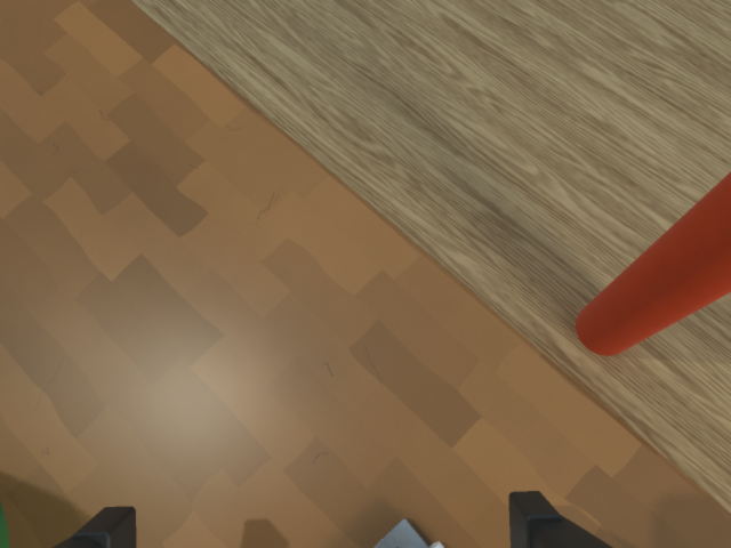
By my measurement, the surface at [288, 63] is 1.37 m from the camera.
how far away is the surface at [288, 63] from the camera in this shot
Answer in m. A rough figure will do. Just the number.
1.37

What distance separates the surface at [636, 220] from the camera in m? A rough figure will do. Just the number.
1.18

